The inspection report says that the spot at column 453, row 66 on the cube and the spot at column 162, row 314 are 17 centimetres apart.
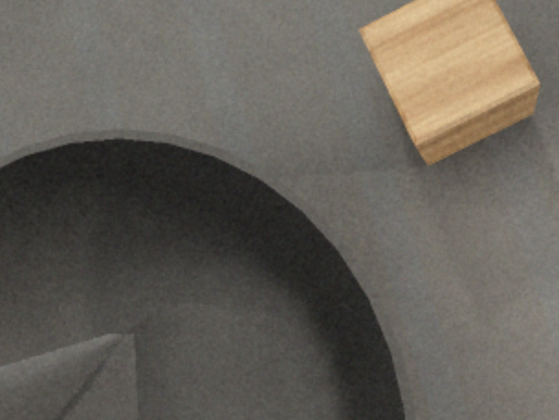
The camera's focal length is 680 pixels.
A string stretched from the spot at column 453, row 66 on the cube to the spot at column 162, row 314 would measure 17 centimetres.
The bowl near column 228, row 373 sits 30.8 centimetres from the camera.
